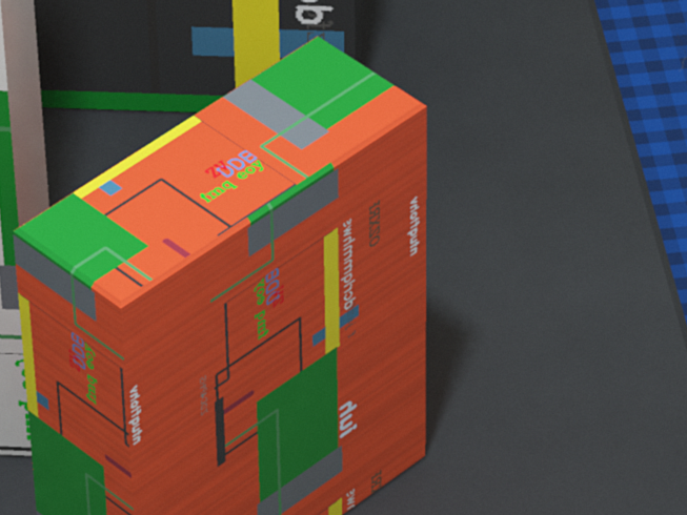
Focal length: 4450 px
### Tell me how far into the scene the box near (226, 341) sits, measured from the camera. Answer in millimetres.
About 785 mm.

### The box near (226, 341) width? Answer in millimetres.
About 88 mm.

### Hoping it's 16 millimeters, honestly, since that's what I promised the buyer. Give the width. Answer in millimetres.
About 88 mm.

